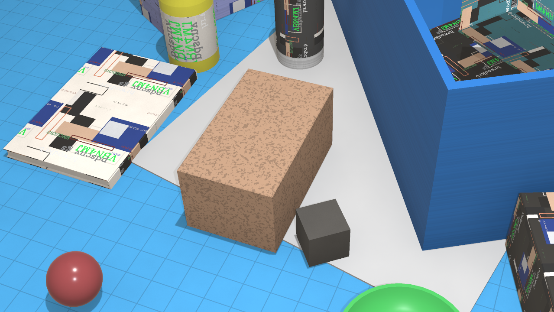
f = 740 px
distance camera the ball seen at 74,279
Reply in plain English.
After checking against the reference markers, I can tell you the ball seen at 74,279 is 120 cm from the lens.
120 cm from the camera.
